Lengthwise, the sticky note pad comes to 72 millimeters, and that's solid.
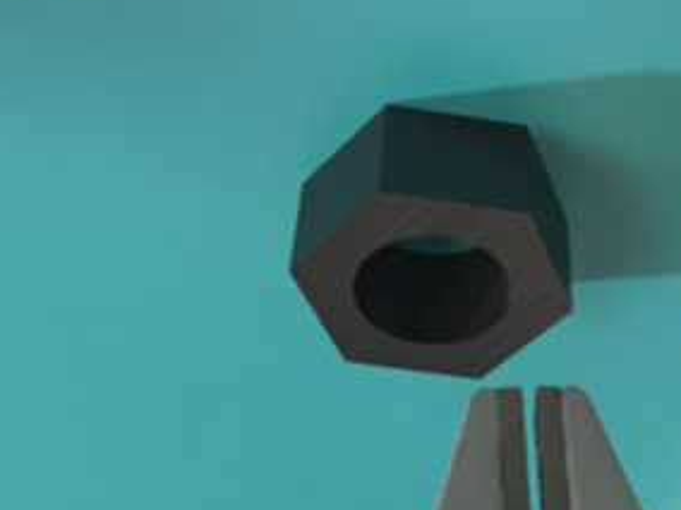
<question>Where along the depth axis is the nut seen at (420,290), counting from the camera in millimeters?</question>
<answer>Close to 228 millimeters.</answer>
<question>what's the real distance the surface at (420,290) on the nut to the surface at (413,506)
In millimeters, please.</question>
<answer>Just about 75 millimeters.</answer>
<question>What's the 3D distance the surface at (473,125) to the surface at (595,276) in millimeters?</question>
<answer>Just about 42 millimeters.</answer>
